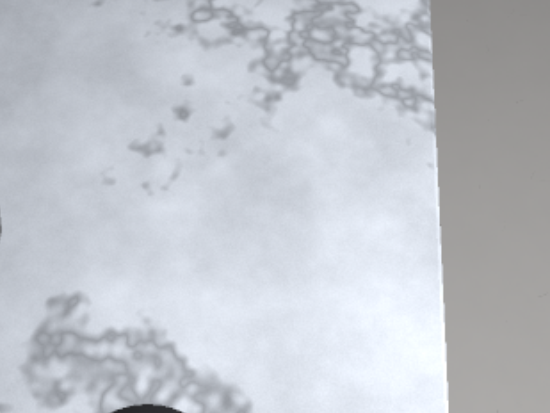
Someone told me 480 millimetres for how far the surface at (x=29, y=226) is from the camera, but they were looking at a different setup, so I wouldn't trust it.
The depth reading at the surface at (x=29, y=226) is 452 millimetres.
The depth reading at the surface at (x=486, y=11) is 1468 millimetres.
